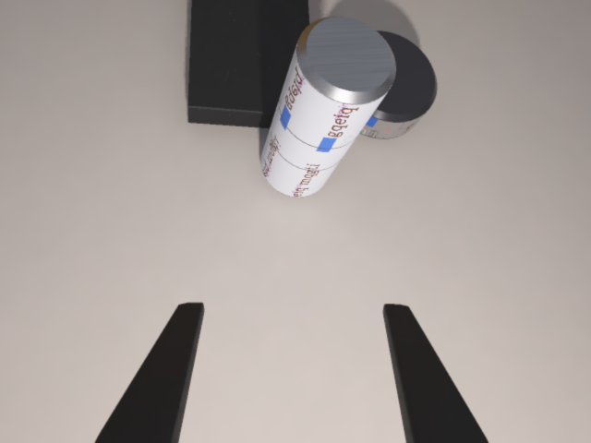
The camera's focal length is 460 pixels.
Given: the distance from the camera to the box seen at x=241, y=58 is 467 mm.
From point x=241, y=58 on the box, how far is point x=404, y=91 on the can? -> ~172 mm
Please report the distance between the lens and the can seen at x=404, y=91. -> ~478 mm
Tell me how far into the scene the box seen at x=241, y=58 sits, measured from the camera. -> 467 mm
